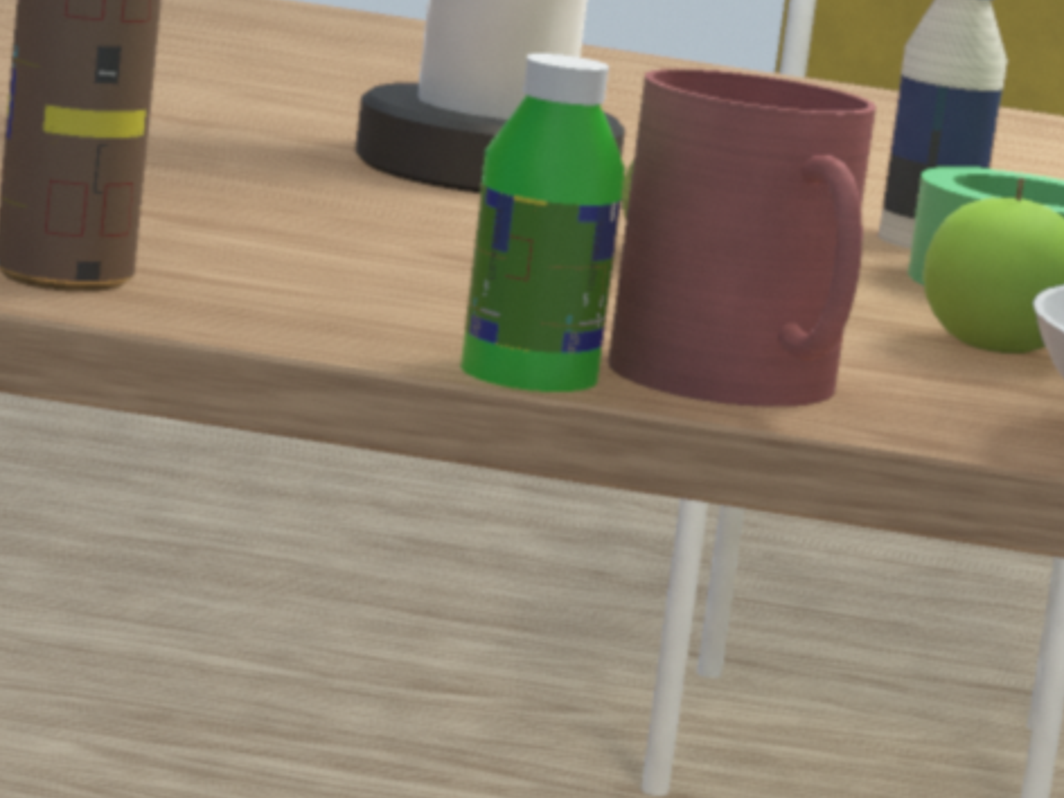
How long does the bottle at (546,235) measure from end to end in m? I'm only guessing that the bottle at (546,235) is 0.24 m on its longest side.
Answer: 0.122 m
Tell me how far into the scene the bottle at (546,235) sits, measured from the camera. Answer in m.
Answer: 1.07 m
